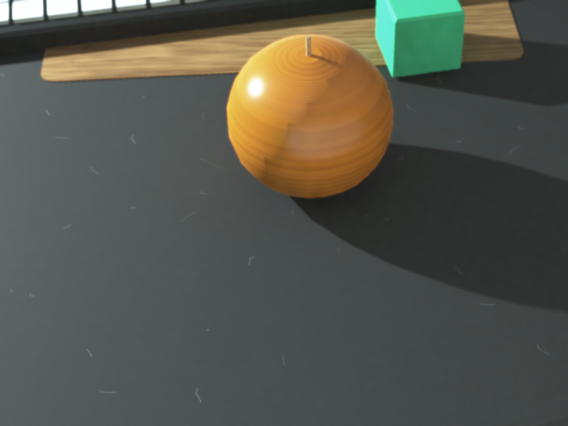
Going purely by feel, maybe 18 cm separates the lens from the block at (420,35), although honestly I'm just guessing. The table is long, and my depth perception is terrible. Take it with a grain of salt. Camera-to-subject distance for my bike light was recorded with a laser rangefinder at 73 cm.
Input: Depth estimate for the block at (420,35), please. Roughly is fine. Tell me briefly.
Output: The range from the camera to the block at (420,35) is 57 cm.
